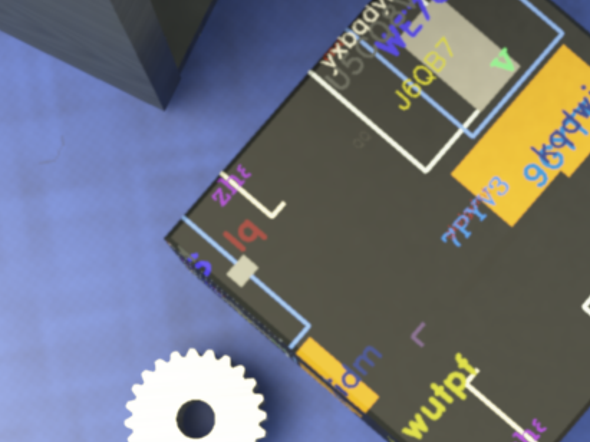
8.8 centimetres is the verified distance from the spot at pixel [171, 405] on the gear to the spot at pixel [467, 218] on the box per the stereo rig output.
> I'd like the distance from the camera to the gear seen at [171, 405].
49.4 centimetres
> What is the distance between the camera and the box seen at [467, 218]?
44.1 centimetres
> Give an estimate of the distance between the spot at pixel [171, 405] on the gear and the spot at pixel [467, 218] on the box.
8.8 centimetres
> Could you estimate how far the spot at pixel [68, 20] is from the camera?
45 centimetres
